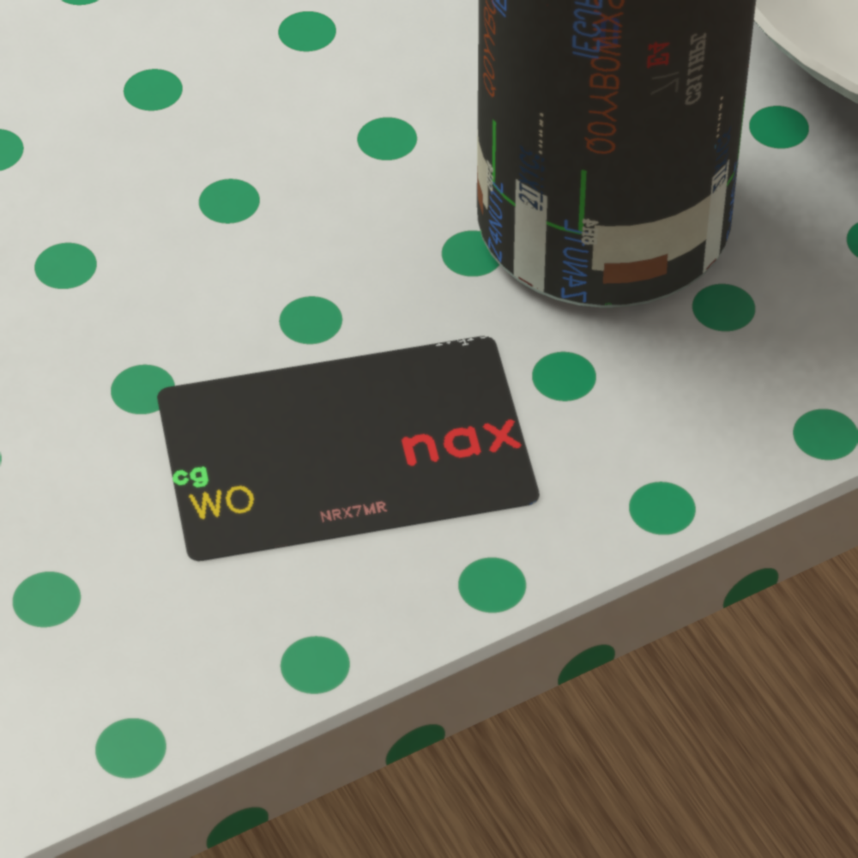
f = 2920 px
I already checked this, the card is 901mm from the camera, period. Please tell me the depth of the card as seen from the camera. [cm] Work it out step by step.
Depth ≈ 90.1 cm (as stated)
So the depth is 90.1 cm.
